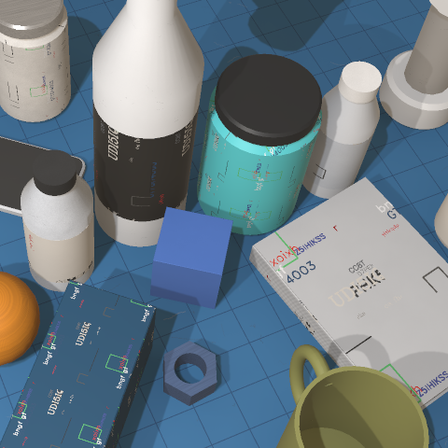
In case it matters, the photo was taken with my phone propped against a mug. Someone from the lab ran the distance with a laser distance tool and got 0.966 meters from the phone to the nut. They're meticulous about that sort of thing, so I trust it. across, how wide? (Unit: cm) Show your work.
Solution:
Depth ~ 96.6 cm, as given
Edge pixels: (163, 373), (216, 373)
Span in the image = 216 - 163 = 53 px
Focal length ~ 960 px
Physical span = depth * span in the image / focal length = 96.6 * 53 / 960 = 5.3 cm
